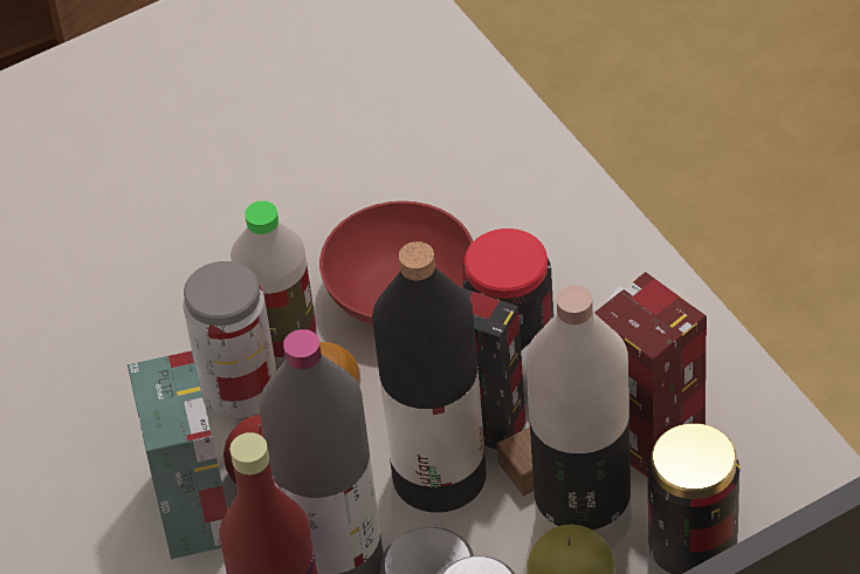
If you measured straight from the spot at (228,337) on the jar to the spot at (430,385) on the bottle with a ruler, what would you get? 0.8 feet
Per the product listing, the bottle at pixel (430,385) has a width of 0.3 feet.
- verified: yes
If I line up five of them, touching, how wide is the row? 1.5 feet
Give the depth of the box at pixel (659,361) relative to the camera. 9 feet
